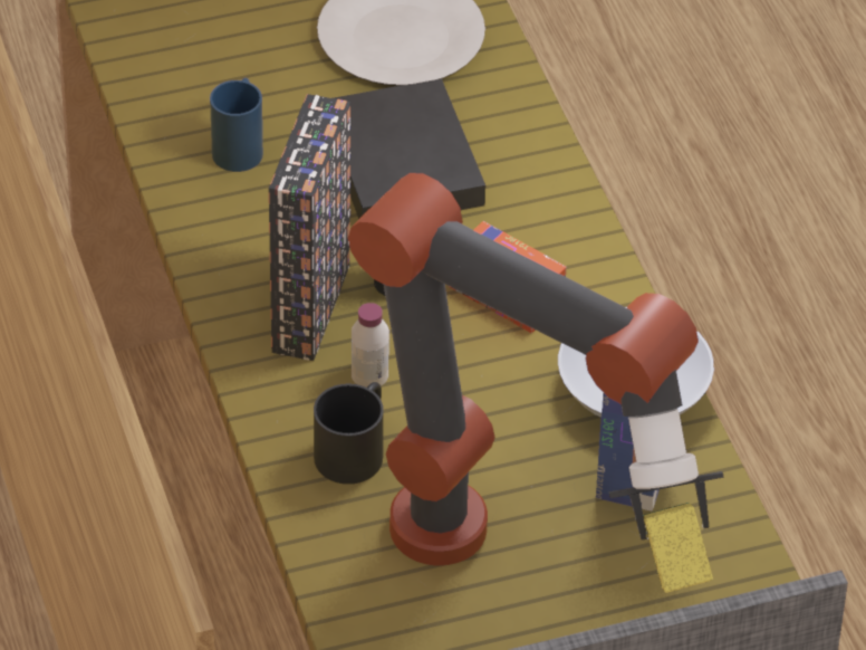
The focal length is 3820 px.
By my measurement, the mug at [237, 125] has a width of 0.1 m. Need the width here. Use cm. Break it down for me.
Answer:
Real size = 10.0 cm (as stated)
Answer: 10.0 cm
